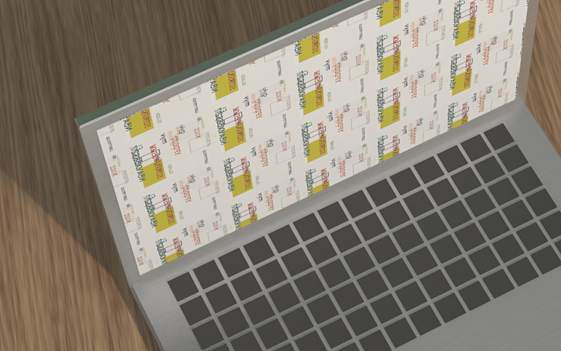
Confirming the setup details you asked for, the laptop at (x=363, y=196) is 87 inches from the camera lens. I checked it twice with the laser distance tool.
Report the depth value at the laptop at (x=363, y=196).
87 inches
